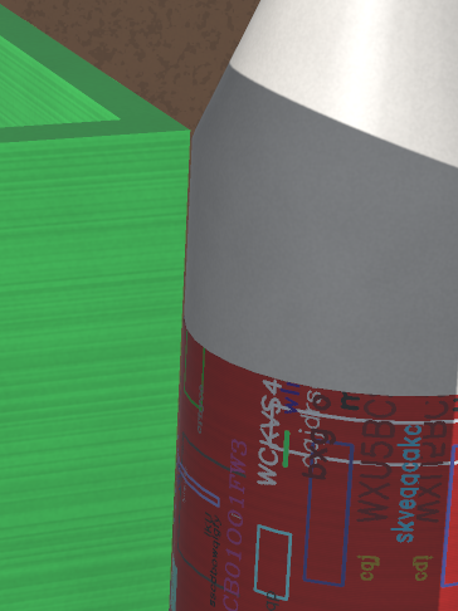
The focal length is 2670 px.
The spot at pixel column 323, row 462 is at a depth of 49 centimetres.
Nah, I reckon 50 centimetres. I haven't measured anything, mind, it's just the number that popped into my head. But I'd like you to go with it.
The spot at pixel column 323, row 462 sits 49 centimetres from the camera.
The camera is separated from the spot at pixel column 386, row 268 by 48 centimetres.
